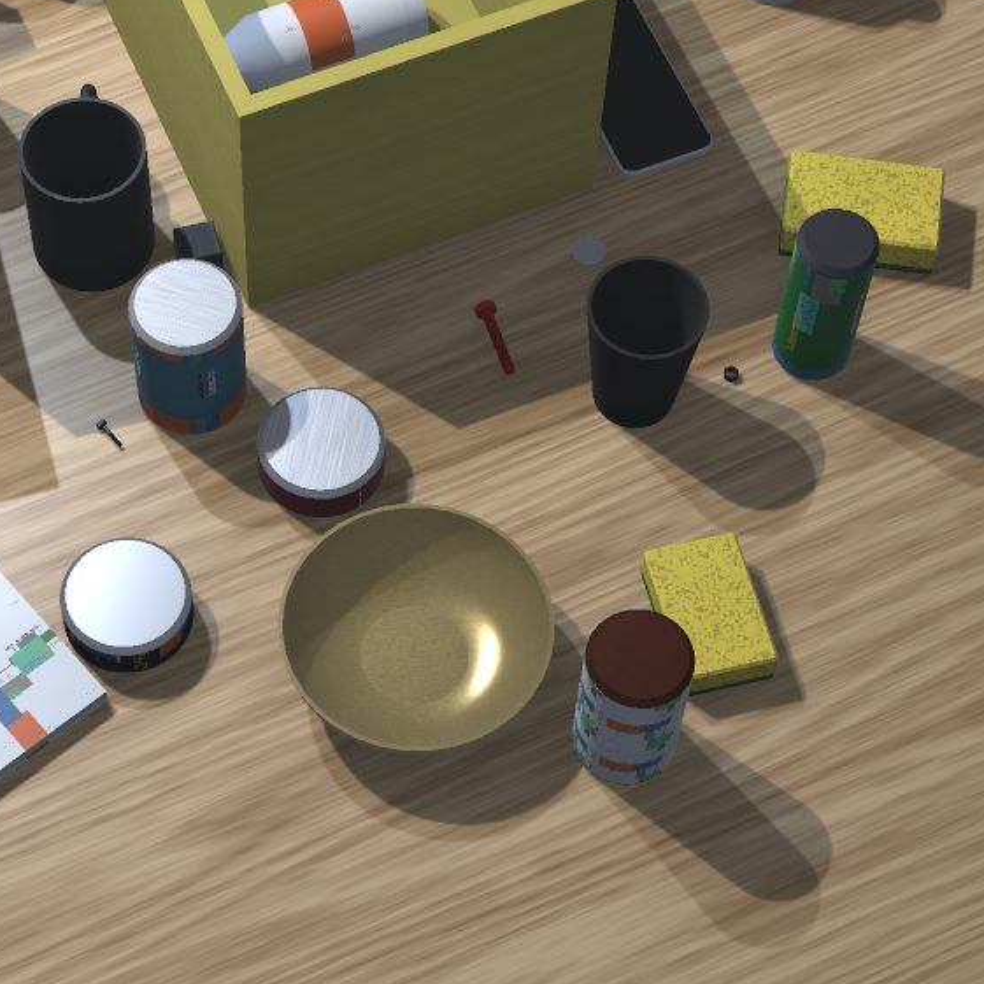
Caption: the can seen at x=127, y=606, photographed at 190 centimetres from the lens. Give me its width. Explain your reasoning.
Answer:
Depth = 190.0 cm (given)
Endpoints: (60, 606), (192, 606)
Size in pixels = 192 − 60 = 132 px
Focal length ≈ 2990 px
True size = depth × size in pixels ÷ focal length = 190.0 × 132 ÷ 2990 = 8.4 cm
